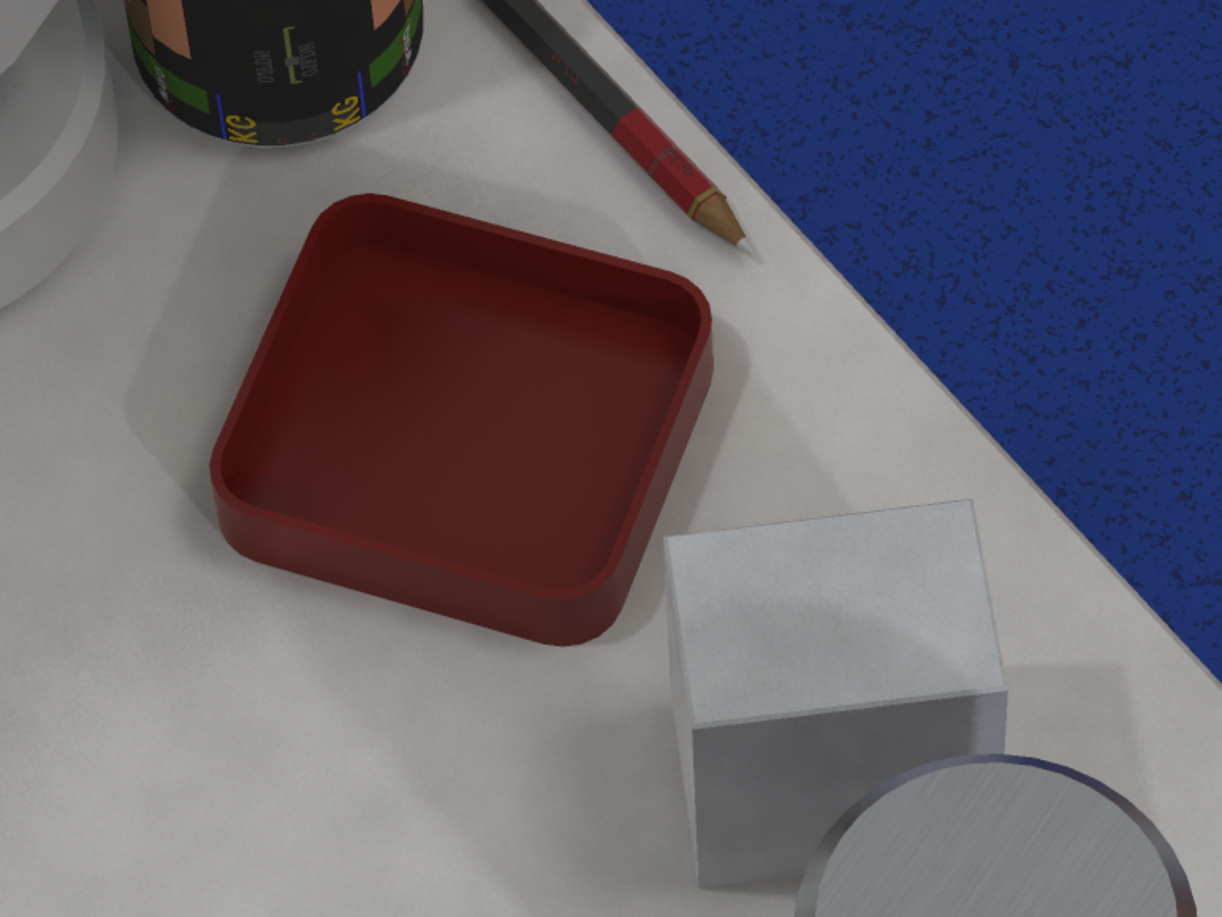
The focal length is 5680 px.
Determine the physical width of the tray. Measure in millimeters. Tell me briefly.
Close to 93 mm.
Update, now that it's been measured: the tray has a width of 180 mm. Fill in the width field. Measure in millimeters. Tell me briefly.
Using the given value, 180 mm.
